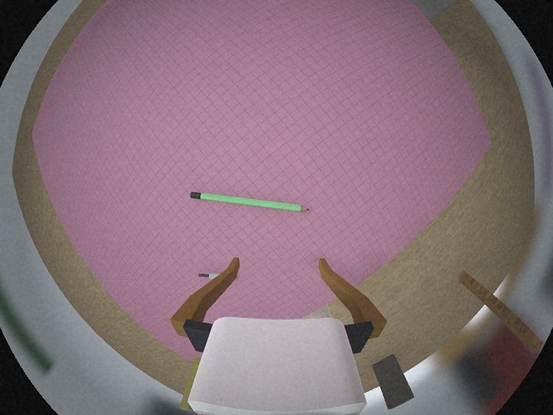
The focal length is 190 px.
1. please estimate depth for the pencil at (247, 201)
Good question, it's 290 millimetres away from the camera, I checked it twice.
The stated value is 290 millimetres.
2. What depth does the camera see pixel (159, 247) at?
Depth: 326 millimetres.
